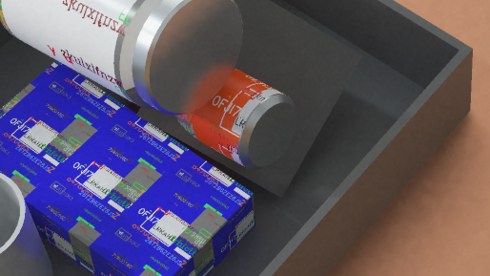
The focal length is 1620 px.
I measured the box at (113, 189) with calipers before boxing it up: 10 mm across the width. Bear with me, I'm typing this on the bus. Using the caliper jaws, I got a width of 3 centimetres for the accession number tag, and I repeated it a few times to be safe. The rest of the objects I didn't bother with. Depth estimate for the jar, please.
97 centimetres
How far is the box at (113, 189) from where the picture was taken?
102.7 centimetres
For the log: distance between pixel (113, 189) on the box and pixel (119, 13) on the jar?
12.4 centimetres
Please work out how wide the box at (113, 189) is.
It looks closer to 10 centimetres, so I'd double-check that 10 mm.
